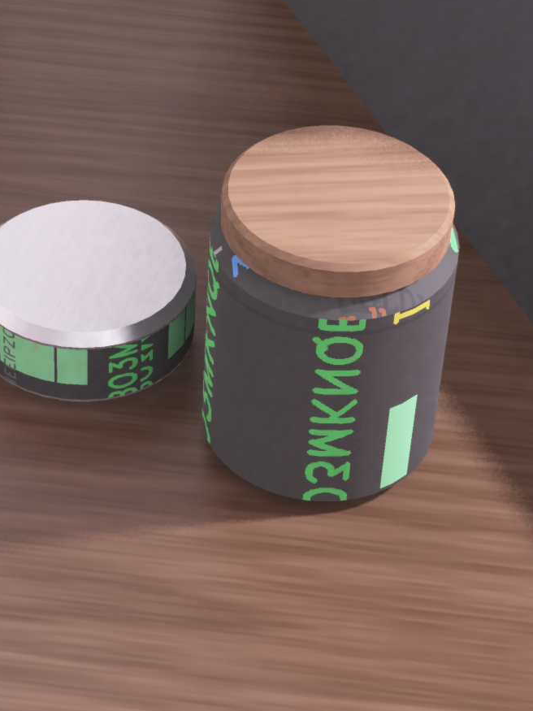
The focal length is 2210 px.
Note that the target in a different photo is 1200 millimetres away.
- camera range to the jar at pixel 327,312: 730 millimetres.
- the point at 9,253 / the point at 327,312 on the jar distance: 159 millimetres.
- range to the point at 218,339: 767 millimetres.
